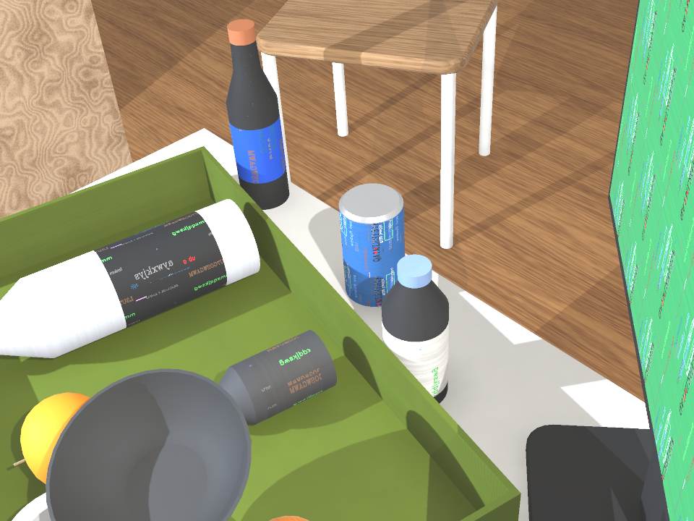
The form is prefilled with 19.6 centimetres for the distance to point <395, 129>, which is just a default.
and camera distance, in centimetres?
239.5 centimetres
